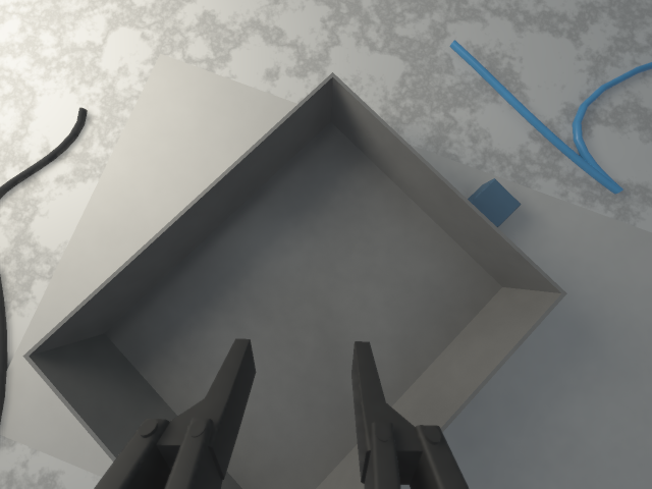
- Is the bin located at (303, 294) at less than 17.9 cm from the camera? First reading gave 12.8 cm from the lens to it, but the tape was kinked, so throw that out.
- No.
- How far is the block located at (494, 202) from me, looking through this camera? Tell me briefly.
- I'd say 23.3 cm.
